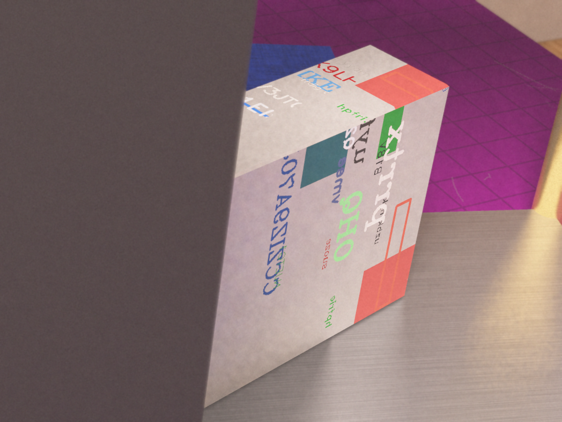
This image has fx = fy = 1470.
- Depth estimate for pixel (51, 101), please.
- 23.4 centimeters
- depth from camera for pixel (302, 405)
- 52.1 centimeters
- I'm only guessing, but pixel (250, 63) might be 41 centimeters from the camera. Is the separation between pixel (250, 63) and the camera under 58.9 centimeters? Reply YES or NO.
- NO
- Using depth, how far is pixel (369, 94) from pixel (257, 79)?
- 25 centimeters
